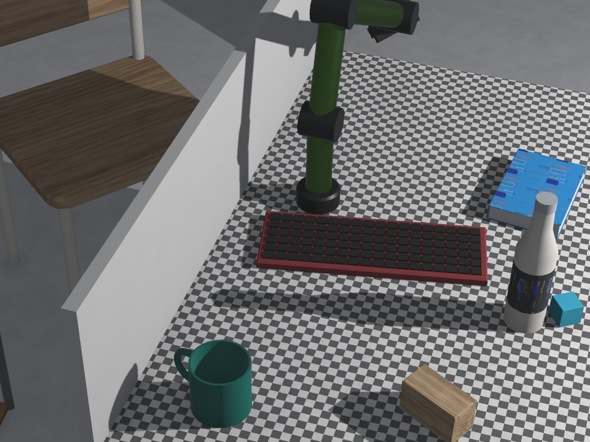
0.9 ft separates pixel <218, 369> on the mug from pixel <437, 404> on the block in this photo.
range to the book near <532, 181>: 5.9 ft
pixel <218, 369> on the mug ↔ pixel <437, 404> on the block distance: 0.9 ft
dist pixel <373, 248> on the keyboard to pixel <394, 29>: 1.1 ft
